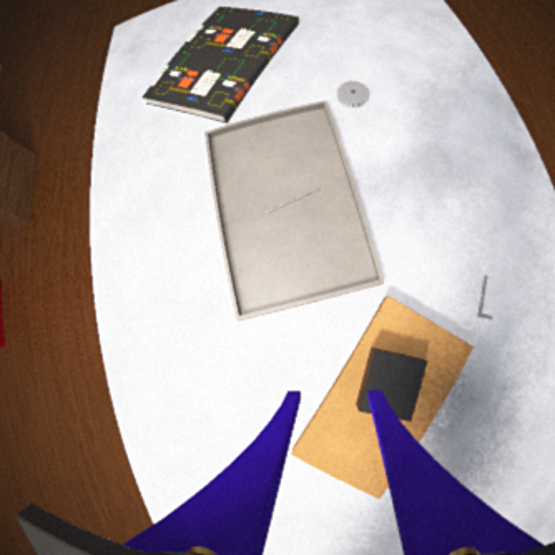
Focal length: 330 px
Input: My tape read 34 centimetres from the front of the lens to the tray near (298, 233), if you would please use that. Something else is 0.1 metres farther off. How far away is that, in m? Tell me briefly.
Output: Going by the figure you gave, it's 0.44 metres.
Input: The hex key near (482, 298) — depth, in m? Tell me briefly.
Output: 0.298 metres.
